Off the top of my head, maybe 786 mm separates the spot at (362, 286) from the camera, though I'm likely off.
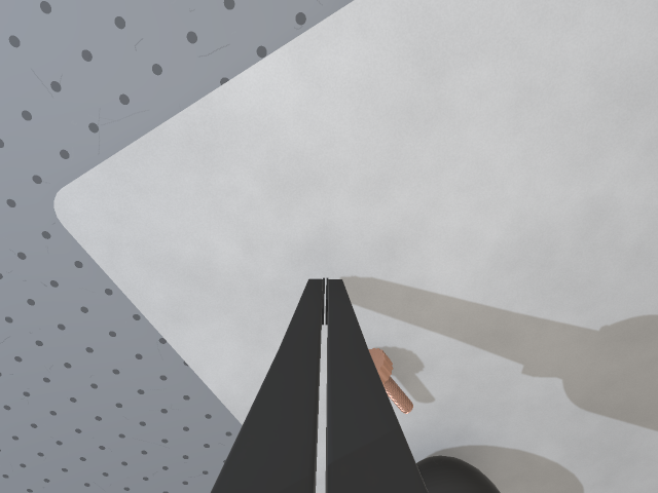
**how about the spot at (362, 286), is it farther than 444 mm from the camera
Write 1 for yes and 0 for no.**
0

